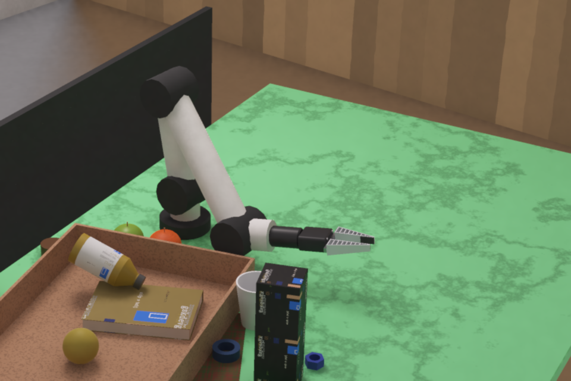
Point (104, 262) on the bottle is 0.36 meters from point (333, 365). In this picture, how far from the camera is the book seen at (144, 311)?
1.83 meters.
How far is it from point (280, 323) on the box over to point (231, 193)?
0.35 meters.
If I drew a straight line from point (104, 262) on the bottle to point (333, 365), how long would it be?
0.36 meters.
